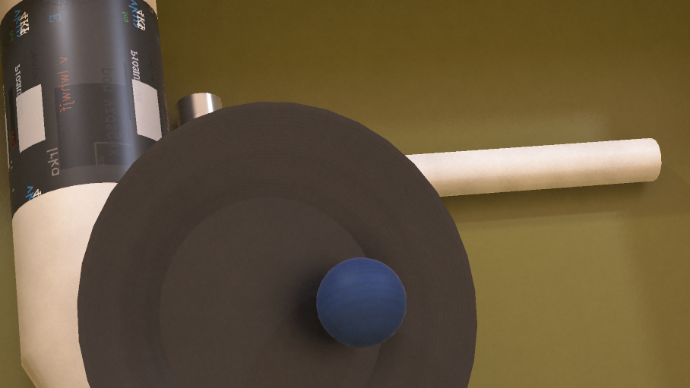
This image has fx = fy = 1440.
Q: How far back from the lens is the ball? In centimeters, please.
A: 66
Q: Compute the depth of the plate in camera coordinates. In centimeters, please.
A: 68
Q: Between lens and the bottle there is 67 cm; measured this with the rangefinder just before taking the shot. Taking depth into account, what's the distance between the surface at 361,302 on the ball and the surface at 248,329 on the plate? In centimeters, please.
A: 5
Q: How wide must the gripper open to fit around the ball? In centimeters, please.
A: 4
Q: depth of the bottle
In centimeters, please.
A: 67
